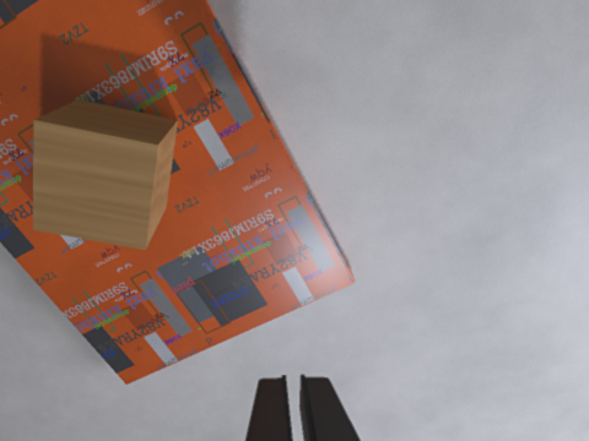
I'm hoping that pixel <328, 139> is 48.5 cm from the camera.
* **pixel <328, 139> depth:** 21.6 cm.
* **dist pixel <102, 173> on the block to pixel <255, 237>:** 8.5 cm.
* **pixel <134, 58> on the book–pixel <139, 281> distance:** 11 cm.
